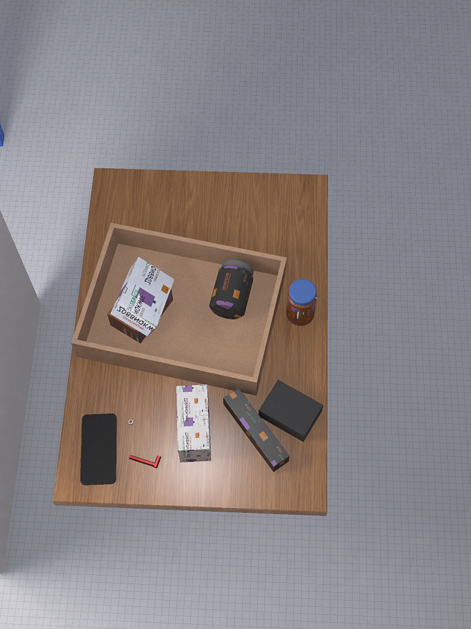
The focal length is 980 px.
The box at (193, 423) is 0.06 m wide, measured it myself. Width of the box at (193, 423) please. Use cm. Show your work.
Physical size ≈ 6.0 cm (given)
Answer: 6.0 cm
